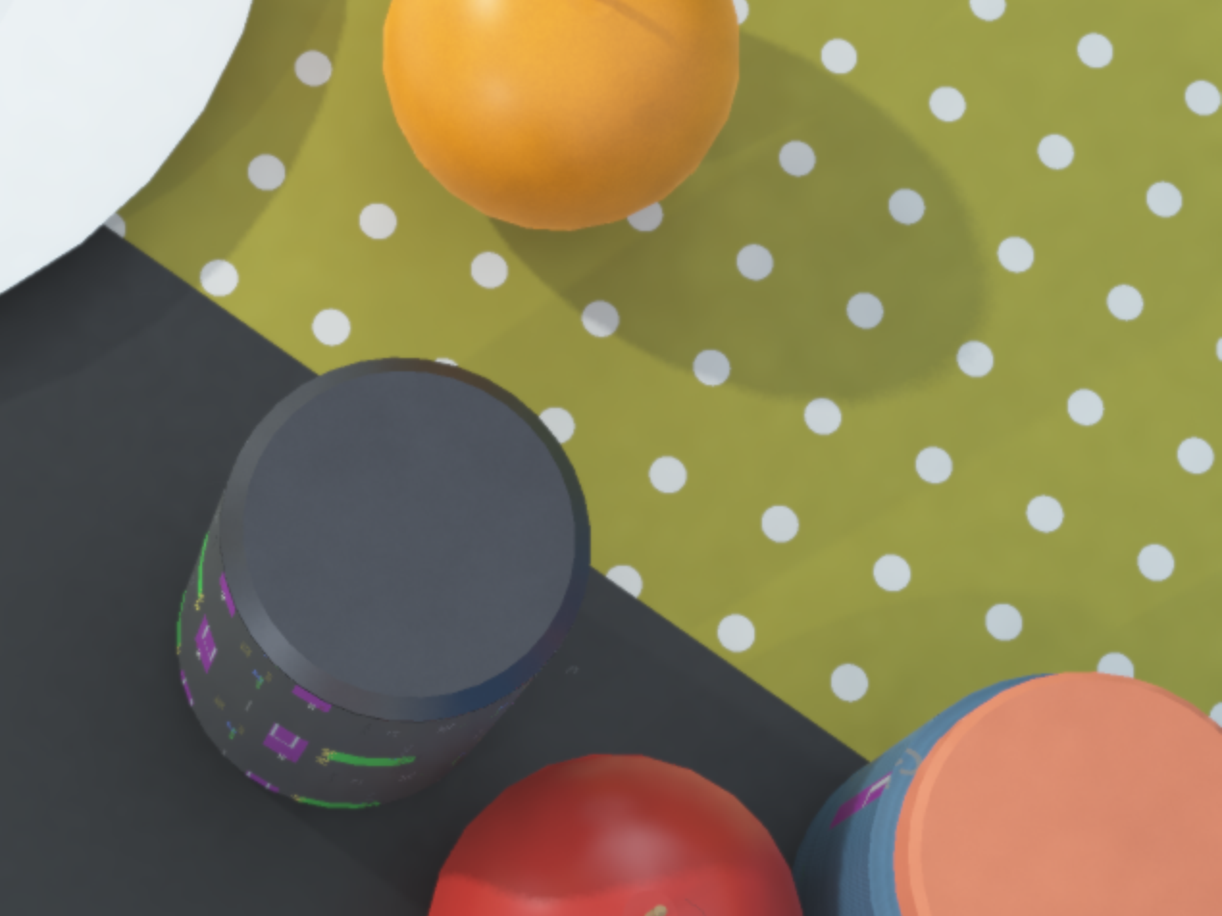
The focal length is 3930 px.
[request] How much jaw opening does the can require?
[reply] 2.8 inches
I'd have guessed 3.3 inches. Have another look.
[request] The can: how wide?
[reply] 2.8 inches
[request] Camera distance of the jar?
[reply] 30.7 inches
